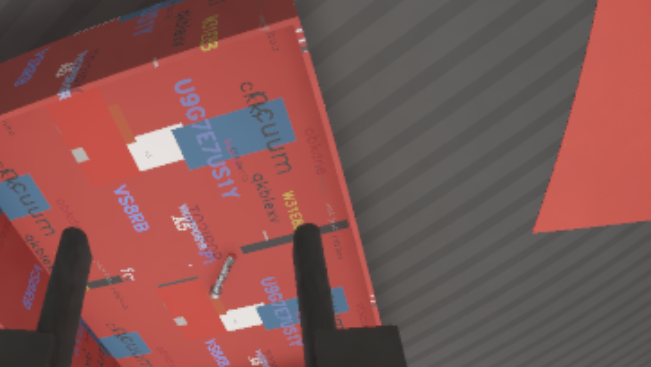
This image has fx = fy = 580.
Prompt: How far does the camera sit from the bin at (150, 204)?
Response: The depth is 0.295 m.

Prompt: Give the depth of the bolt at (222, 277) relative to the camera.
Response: Looks like 0.327 m.

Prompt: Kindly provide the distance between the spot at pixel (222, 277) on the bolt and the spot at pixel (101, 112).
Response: Roughly 0.122 m in a straight line.

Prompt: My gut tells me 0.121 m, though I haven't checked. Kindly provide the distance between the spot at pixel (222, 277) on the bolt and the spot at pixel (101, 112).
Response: Somewhere around 0.122 m.

